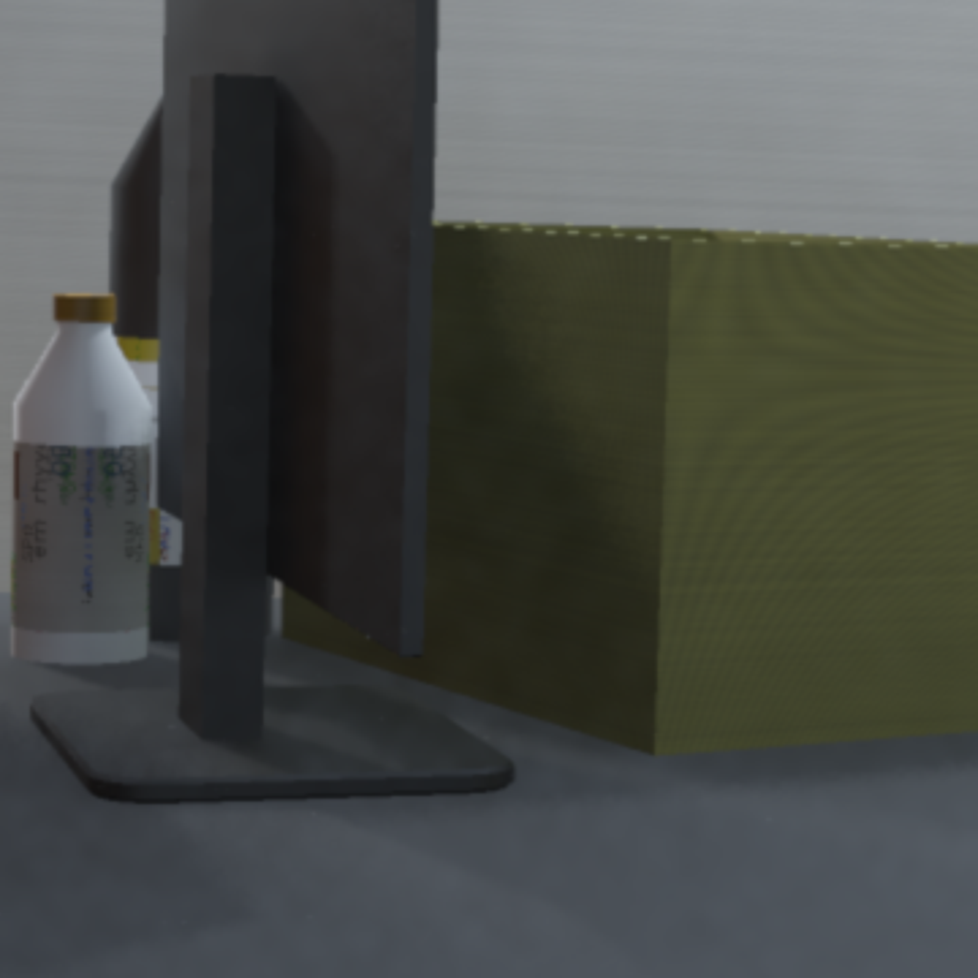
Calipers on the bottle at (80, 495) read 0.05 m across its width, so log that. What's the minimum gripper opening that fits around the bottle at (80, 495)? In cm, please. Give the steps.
True size = 5.0 cm (as stated)
There's nothing to calculate: the width is 5.0 cm.
